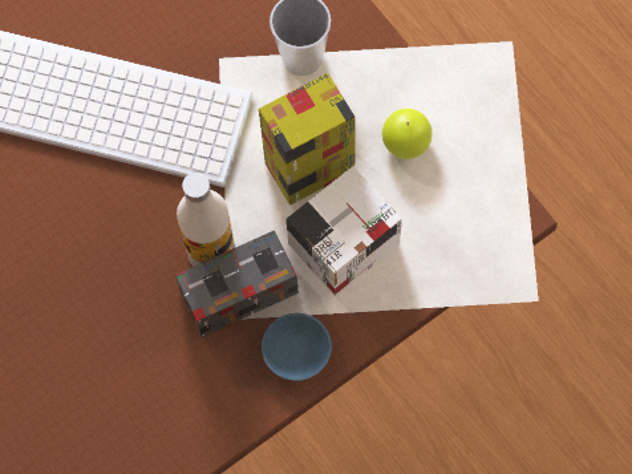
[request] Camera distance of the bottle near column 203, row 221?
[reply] 2.05 metres
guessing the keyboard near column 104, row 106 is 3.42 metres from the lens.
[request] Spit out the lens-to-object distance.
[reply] 2.26 metres
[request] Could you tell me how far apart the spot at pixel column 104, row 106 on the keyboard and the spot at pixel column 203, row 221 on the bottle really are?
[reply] 0.29 metres
